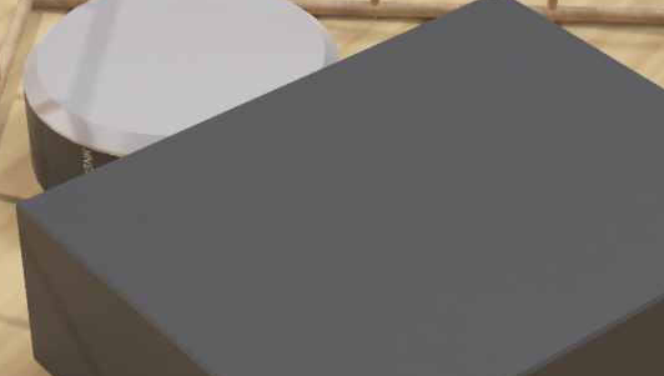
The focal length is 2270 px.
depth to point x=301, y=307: 49.8 cm
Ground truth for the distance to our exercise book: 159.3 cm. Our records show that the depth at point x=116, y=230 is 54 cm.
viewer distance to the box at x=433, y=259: 52.9 cm
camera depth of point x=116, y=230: 54 cm
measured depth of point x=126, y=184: 55.5 cm
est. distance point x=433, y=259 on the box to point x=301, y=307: 3.5 cm
